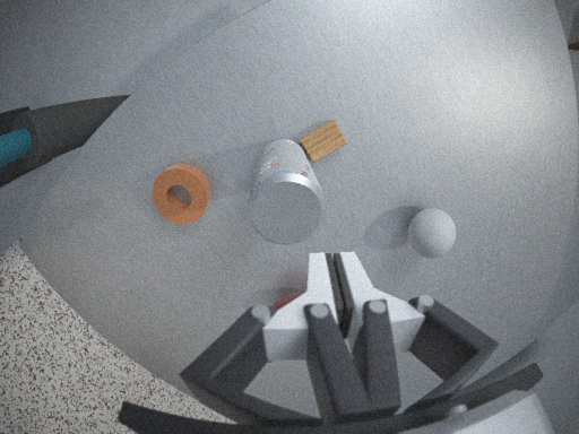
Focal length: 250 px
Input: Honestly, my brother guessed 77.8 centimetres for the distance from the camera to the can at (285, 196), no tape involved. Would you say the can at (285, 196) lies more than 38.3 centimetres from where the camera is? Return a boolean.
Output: false
